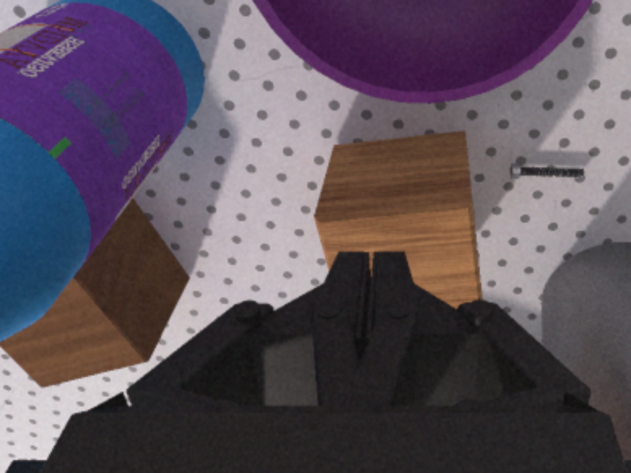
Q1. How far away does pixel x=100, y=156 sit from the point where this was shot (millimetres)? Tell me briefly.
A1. Pixel x=100, y=156 sits about 126 millimetres away.

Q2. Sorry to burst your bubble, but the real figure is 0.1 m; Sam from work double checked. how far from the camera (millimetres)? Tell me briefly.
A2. According to the information above, 100 millimetres.

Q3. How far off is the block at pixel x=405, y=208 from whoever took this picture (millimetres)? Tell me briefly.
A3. That's 117 millimetres.

